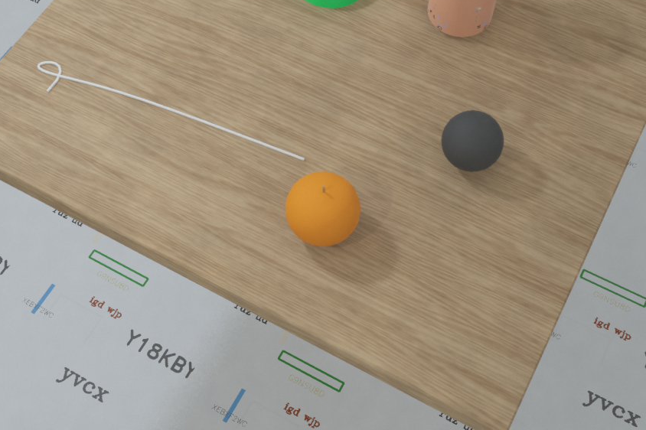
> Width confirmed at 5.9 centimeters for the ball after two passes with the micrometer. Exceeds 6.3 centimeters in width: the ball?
no
